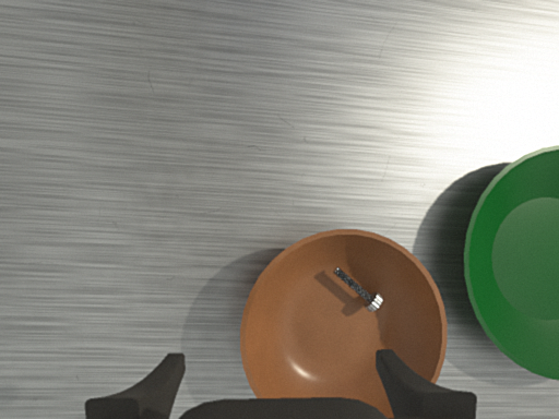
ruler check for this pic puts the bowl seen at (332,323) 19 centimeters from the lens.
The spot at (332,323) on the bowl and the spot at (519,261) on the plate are 10.3 centimeters apart.
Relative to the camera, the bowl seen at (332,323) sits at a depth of 19 centimeters.
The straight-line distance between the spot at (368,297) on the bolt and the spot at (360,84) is 10.6 centimeters.
